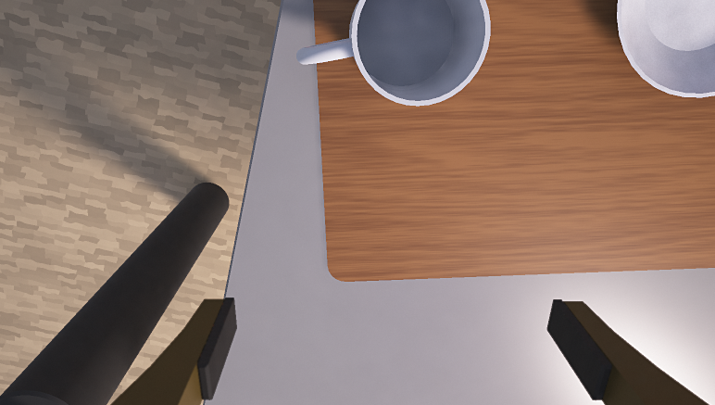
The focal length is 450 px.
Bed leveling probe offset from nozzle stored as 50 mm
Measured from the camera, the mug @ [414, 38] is 335 mm away.
